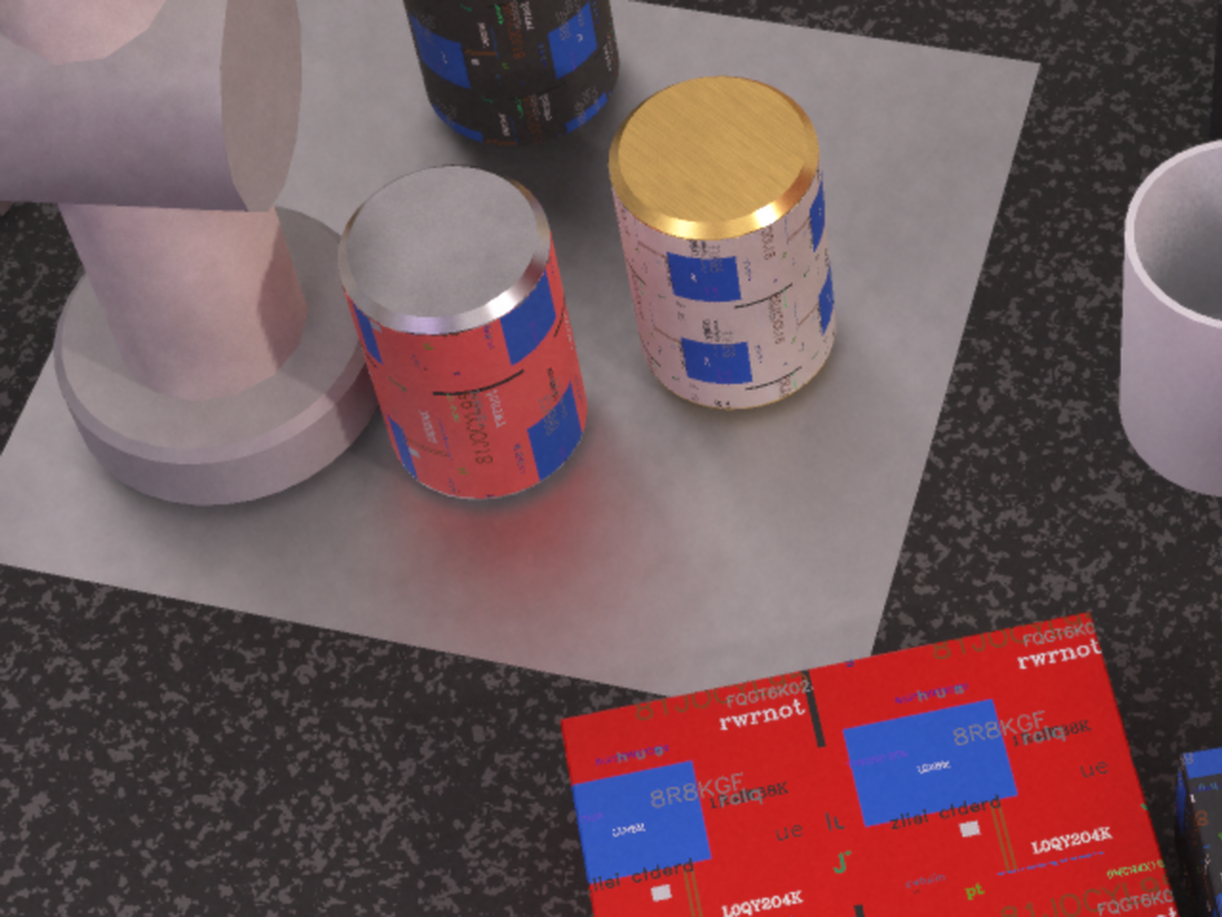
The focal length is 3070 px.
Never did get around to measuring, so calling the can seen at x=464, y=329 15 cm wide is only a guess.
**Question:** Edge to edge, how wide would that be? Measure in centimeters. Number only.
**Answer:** 7.2

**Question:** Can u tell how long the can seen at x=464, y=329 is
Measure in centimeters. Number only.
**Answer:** 12.5

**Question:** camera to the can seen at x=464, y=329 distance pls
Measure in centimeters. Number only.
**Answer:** 103.8

